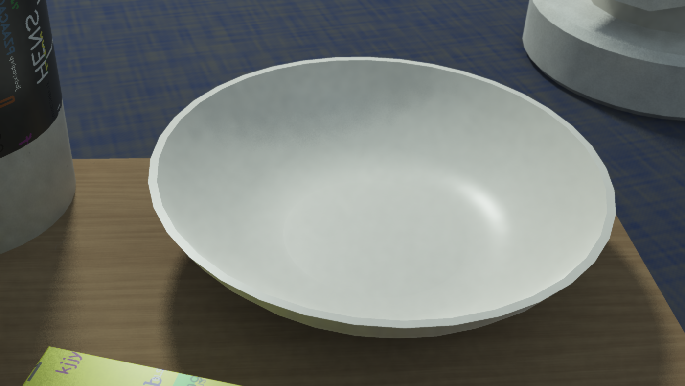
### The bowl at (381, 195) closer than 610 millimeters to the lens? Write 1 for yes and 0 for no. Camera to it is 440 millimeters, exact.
1

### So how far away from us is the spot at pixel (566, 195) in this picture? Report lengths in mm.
It's 405 millimeters away.

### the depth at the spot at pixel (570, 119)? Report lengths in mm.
Depth: 523 millimeters.

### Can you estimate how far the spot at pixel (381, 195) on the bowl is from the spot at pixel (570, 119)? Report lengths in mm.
Straight line: 153 millimeters.

